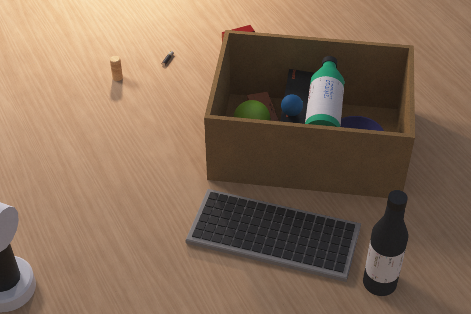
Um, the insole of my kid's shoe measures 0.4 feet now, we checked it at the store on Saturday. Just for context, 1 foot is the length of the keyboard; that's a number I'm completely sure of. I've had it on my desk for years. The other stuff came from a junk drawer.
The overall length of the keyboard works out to 1 foot.
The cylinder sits 6 feet from the camera.
